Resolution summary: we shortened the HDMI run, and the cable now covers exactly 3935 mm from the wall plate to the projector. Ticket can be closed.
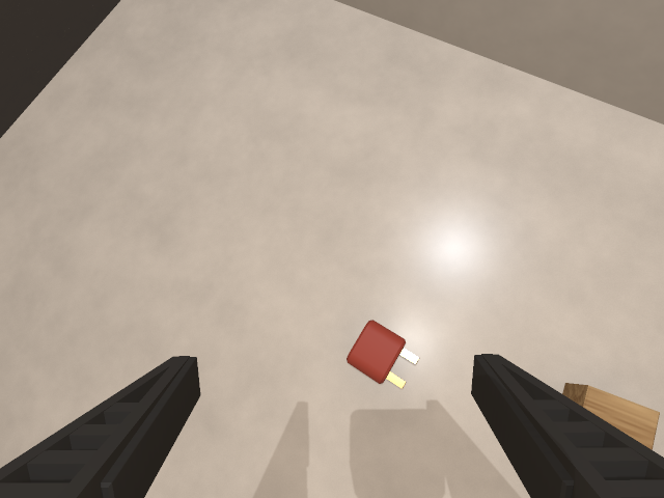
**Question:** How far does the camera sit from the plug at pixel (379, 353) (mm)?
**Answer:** 309

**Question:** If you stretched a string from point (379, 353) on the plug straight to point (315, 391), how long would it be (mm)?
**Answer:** 68

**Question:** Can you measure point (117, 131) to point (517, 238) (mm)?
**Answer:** 450

